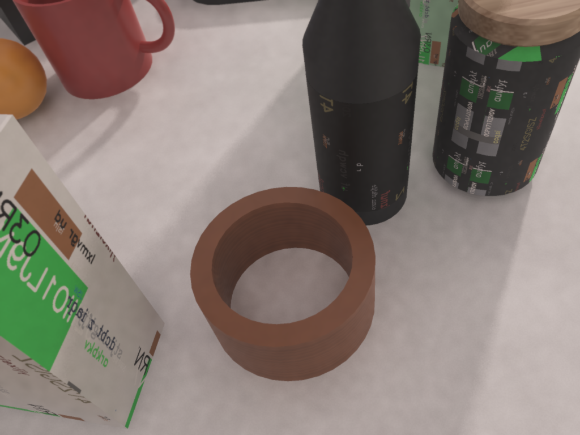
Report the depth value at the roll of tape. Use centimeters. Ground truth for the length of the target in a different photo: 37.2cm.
32.3cm

